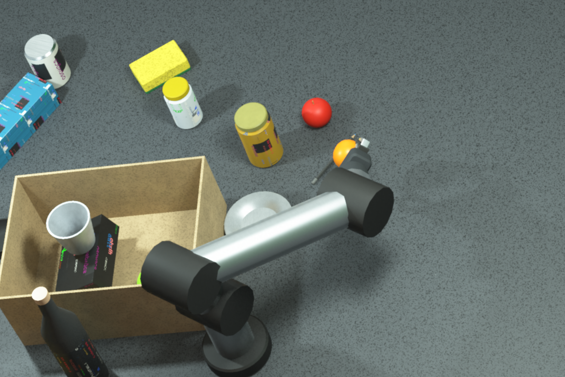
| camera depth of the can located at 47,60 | 4.46m |
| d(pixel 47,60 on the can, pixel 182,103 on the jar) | 0.35m |
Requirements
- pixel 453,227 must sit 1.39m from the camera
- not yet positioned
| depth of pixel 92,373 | 3.99m |
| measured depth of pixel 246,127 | 4.16m |
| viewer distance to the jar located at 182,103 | 4.31m |
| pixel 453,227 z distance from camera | 4.06m |
